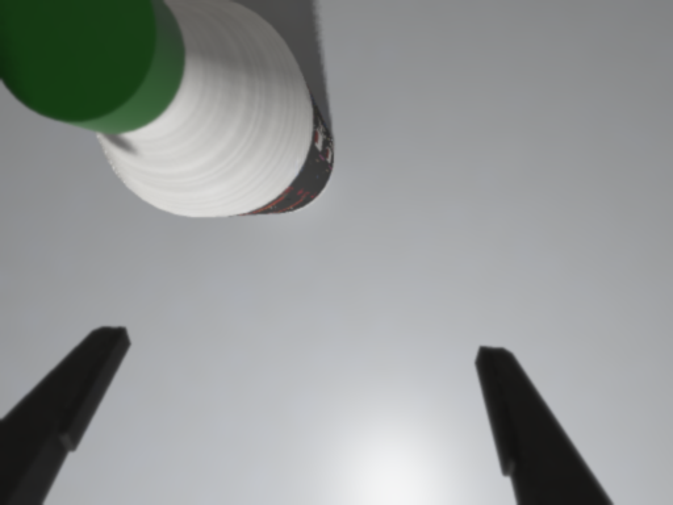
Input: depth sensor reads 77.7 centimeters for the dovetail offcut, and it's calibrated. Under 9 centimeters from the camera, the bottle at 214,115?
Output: No.
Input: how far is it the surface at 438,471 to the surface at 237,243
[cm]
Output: 18.8 centimeters.
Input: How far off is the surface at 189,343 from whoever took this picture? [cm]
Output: 29.8 centimeters.
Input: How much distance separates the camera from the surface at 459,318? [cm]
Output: 28.7 centimeters.
